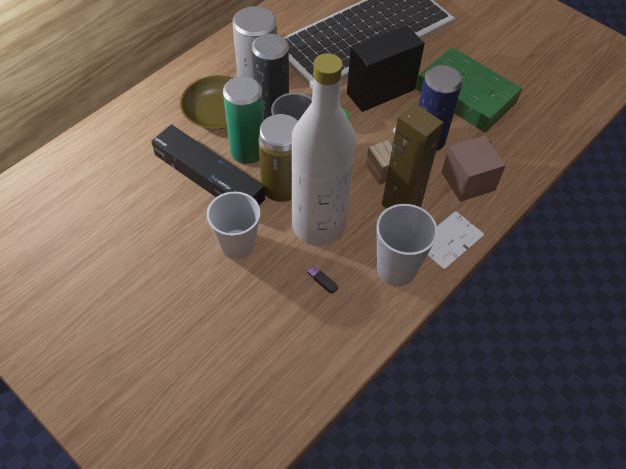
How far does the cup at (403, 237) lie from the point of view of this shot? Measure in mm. 920
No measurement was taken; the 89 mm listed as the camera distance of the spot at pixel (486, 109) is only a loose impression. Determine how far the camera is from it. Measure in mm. 1059
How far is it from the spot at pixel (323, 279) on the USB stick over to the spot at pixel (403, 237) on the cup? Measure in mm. 122
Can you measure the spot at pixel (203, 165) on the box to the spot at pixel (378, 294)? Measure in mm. 309
